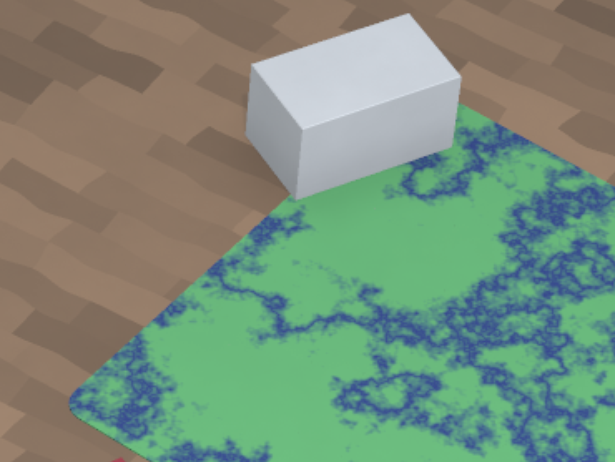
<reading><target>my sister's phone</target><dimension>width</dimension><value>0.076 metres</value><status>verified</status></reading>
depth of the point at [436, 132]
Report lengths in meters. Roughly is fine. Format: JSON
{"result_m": 2.7}
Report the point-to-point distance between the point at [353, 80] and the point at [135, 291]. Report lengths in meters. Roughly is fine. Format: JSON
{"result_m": 0.2}
